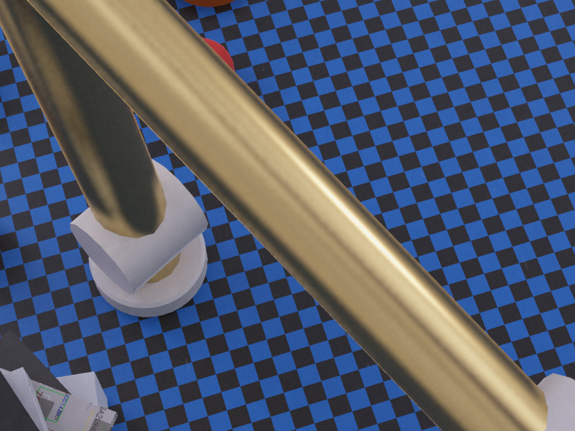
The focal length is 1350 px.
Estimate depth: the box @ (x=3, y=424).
It's about 47.2 in away.
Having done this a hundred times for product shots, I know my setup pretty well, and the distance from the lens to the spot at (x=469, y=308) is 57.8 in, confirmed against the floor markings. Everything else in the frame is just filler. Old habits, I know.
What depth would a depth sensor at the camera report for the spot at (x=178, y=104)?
The depth is 38 in.
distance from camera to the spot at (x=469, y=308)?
I'll go with the given 57.8 in.
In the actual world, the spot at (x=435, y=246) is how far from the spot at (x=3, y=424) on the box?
It comes to 21.6 in.
